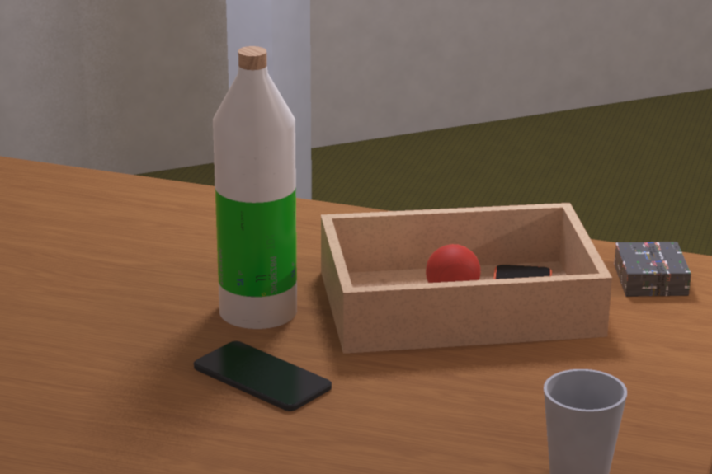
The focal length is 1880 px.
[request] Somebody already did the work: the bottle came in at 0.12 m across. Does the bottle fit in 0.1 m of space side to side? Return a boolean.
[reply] False
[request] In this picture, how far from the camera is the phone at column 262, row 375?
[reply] ~2.79 m
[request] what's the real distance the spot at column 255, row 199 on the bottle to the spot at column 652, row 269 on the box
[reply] ~0.67 m
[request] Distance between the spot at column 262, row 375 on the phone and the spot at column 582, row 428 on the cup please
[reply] ~0.55 m
